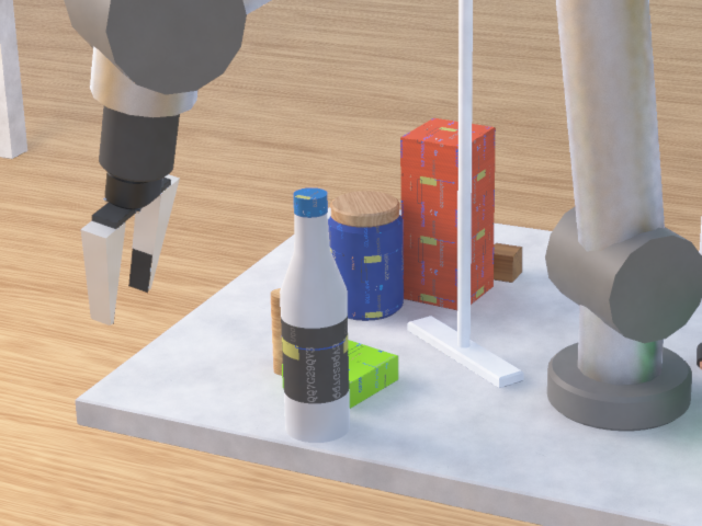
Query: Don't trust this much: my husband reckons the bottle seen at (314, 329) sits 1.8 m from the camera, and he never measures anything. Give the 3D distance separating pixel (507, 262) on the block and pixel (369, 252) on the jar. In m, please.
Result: about 0.19 m
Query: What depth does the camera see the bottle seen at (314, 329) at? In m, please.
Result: about 1.47 m
